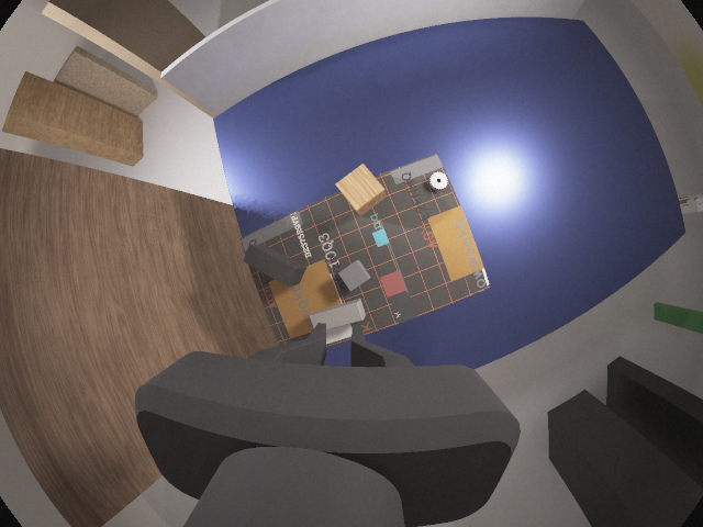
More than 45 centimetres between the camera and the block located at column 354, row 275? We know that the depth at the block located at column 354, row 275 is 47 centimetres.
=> yes
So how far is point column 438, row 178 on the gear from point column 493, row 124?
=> 20 centimetres
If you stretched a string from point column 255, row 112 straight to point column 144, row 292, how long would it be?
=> 56 centimetres
